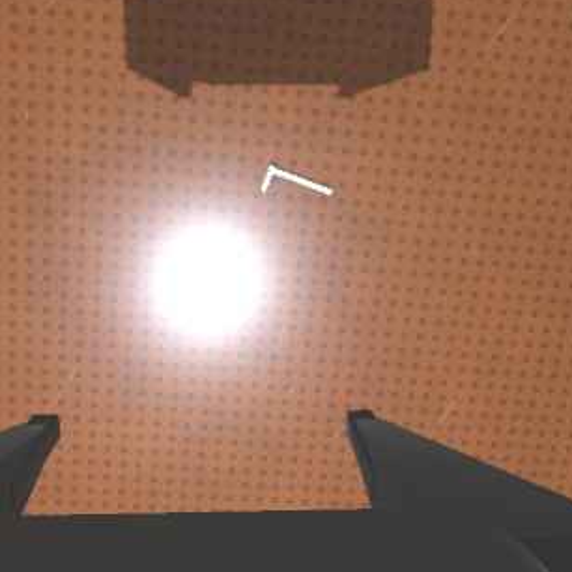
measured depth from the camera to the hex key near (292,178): 37cm
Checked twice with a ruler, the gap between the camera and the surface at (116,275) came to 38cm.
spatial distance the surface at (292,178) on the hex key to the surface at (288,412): 20cm
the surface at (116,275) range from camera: 38cm
